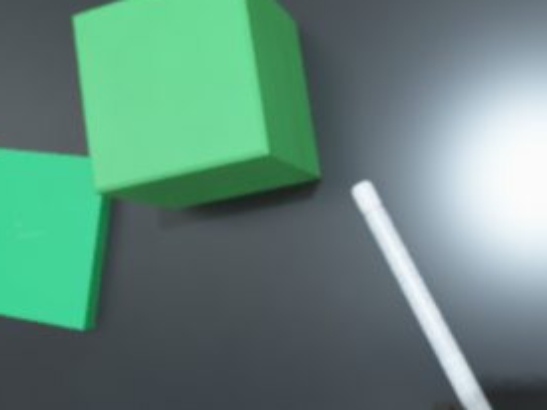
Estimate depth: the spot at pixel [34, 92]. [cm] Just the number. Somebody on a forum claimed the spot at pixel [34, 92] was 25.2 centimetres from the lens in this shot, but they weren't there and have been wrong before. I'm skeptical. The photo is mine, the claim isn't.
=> 33.3
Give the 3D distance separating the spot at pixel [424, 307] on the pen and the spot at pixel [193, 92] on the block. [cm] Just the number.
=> 10.8
